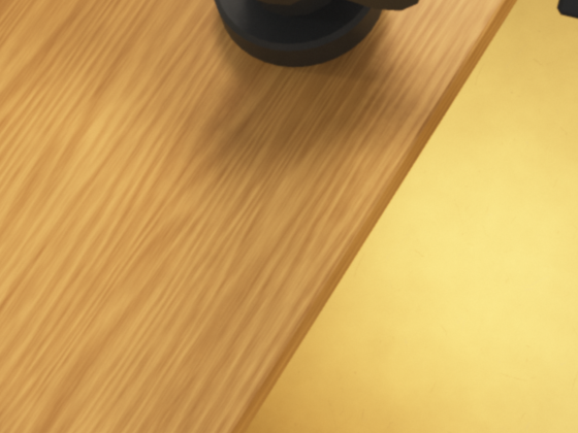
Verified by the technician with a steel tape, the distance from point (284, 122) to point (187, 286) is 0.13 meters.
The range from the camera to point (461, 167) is 1.89 meters.
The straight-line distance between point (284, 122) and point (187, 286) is 0.13 meters.
